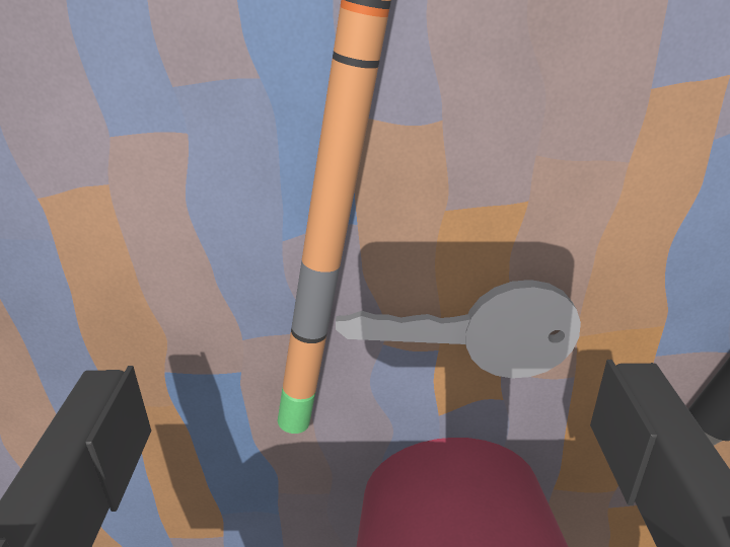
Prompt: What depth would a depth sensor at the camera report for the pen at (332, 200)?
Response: 11 centimeters

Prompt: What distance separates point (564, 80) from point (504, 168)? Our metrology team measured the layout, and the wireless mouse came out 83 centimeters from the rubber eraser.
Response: 2 centimeters

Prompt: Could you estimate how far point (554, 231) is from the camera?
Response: 13 centimeters

